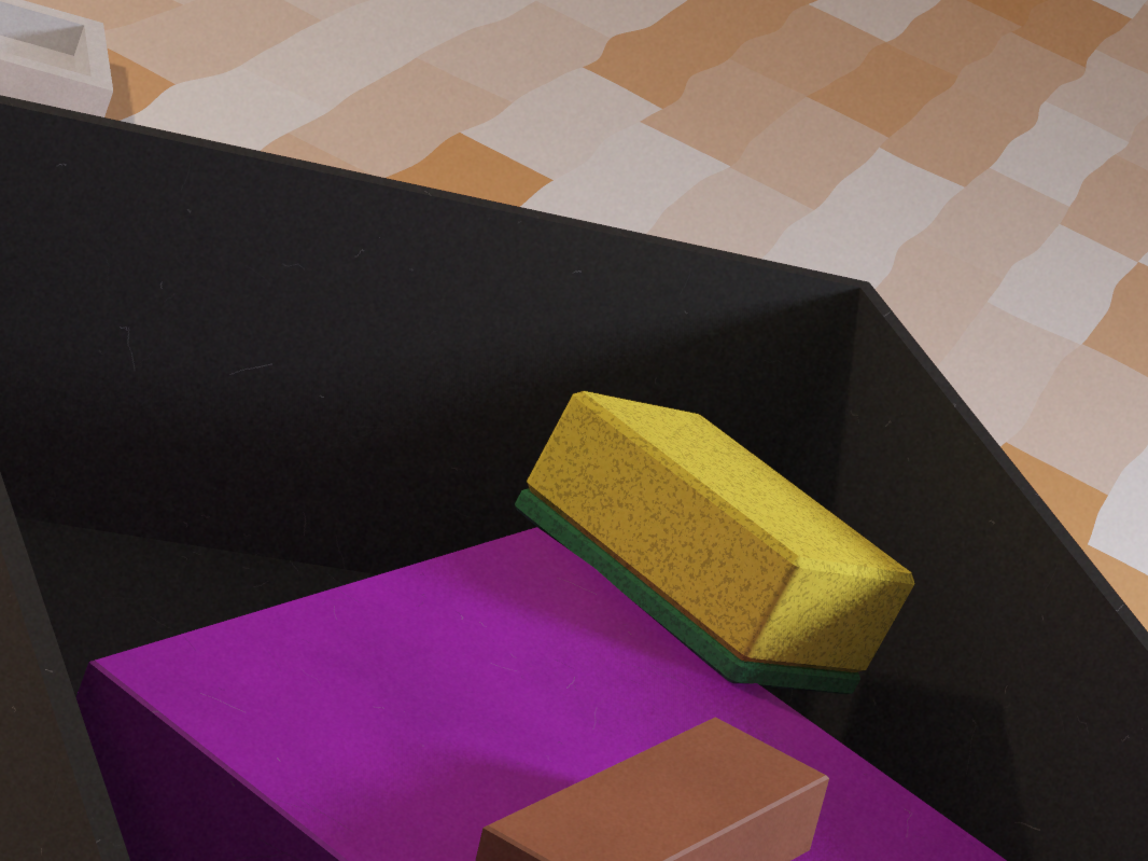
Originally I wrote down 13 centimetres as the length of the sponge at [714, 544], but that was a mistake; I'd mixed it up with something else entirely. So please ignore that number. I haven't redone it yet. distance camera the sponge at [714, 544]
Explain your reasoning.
Actual span: about 10.0 cm
Endpoints: (554, 428), (868, 663)
Span in pixels = sqrt((868 - 554)^2 + (663 - 428)^2) = 392 px
Focal length: about 3410 px
Depth = focal length * actual span / span in pixels = 3410 * 10.0 / 392 = 87.0 cm
